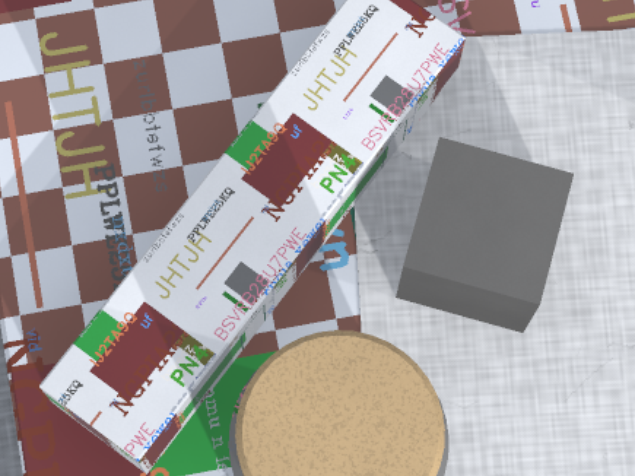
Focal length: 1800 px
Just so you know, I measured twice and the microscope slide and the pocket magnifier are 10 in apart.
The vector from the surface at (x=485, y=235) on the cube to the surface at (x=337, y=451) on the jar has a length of 5 in.
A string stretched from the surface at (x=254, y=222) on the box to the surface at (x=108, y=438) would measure 4 in.
